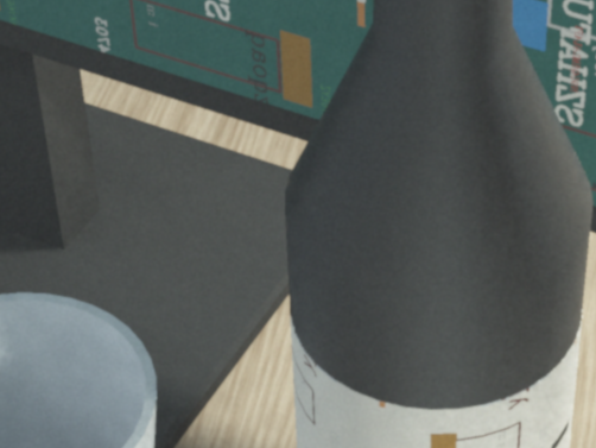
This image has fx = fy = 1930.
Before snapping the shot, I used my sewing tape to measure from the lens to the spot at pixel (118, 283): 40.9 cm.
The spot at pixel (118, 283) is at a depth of 40.9 cm.
